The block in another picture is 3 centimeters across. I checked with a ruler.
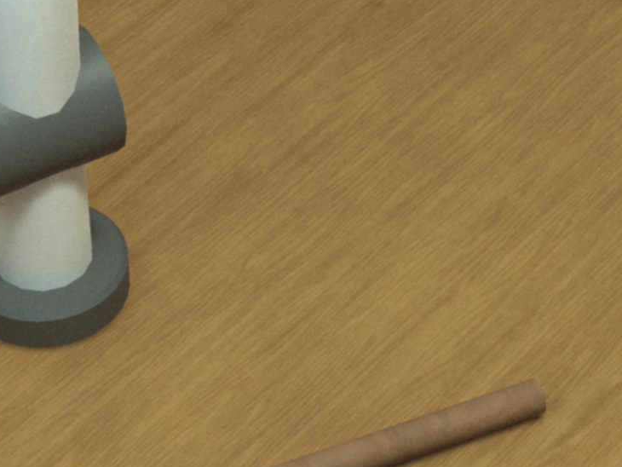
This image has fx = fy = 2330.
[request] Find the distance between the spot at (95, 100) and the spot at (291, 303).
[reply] 24 centimeters.
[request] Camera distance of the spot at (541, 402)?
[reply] 158 centimeters.
